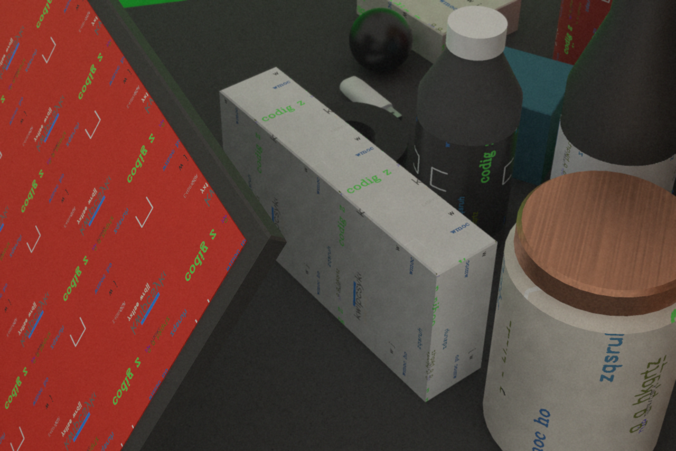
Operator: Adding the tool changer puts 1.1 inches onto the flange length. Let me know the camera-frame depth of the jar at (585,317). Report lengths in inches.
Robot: Relative to the camera, the jar at (585,317) sits at a depth of 19.7 inches.
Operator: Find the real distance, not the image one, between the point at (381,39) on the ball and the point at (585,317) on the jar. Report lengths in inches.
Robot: The Euclidean distance from the point at (381,39) on the ball to the point at (585,317) on the jar measures 13.4 inches.
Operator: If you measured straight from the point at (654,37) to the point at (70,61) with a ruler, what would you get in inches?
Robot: The straight-line distance between the point at (654,37) and the point at (70,61) is 10.2 inches.
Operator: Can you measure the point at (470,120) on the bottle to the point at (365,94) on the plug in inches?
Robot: From the point at (470,120) on the bottle to the point at (365,94) on the plug it is 7 inches.
